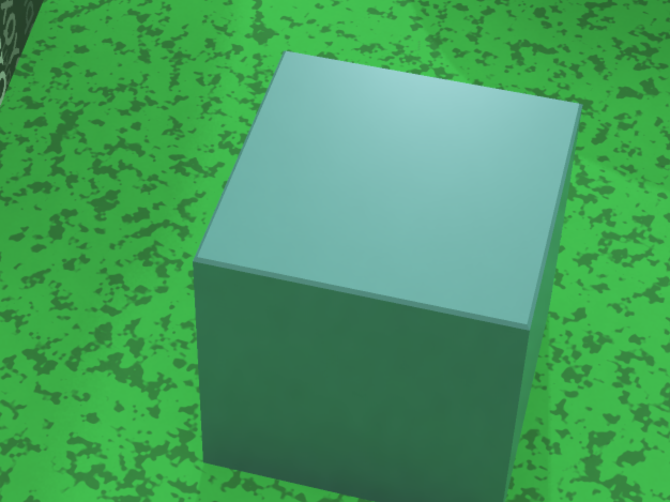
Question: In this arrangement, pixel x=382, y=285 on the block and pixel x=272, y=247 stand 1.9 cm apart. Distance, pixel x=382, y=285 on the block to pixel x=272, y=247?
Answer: 1.9 cm

